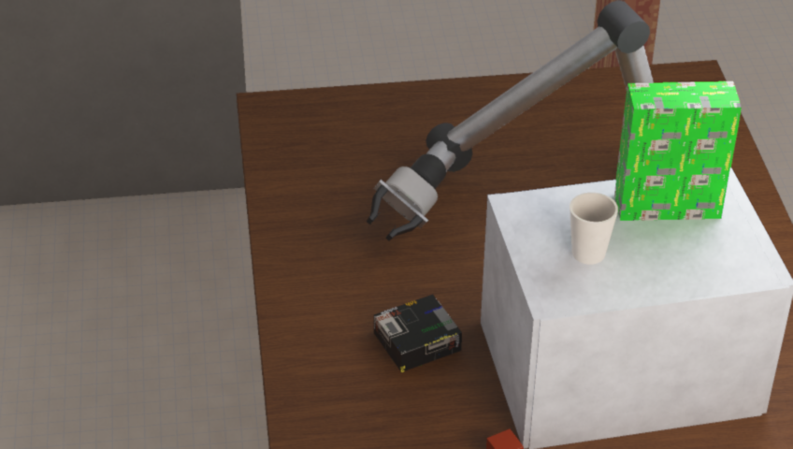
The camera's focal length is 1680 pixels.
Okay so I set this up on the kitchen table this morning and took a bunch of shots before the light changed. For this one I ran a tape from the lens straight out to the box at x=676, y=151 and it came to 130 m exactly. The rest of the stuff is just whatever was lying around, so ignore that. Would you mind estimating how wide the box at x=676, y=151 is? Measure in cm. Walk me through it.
130 m can't be right, so I'll go by the picture.
Distance ≈ 240.2 cm
Endpoints: (619, 151), (733, 151)
Apparent size = 733 − 619 = 114 px
Actual size = distance × apparent size ÷ focal length = 240.2 × 114 ÷ 1680 = 16.3 cm
